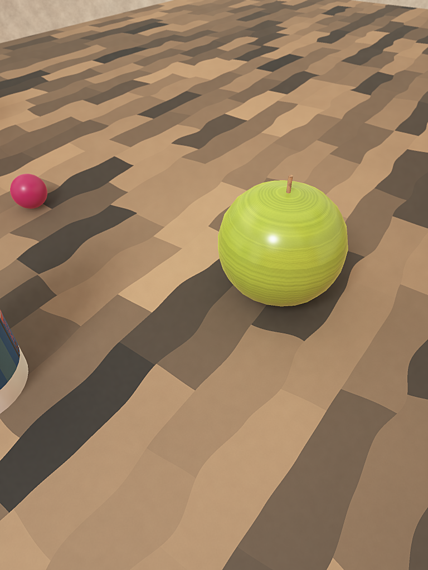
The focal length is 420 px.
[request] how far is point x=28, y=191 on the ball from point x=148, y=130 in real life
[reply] 18.3 centimeters.
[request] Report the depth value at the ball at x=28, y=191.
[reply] 33.8 centimeters.
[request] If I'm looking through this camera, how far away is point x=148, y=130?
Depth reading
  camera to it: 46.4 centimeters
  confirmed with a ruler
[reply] 46.4 centimeters.
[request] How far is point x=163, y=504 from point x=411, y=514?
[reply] 10.7 centimeters.
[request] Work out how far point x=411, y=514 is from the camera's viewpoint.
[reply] 17.9 centimeters.
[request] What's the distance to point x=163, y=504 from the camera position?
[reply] 18.3 centimeters.
